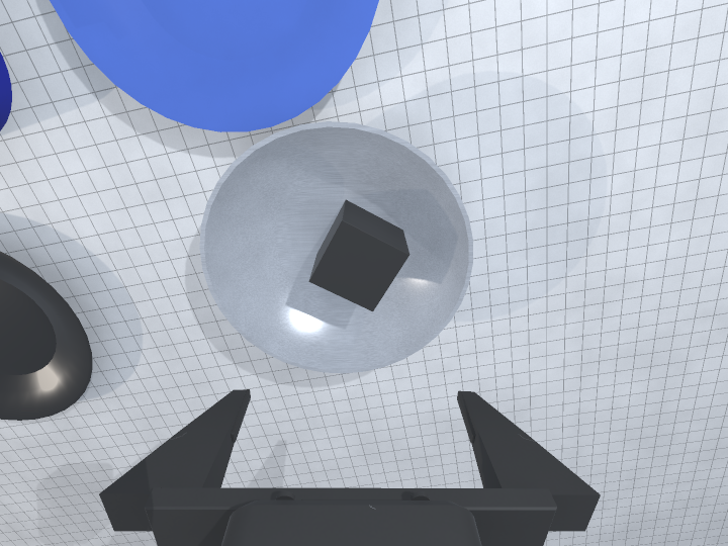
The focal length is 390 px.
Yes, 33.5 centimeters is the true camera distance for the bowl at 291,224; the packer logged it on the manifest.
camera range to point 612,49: 28.2 centimeters
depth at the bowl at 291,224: 33.5 centimeters
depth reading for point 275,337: 34 centimeters
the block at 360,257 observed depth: 28.6 centimeters
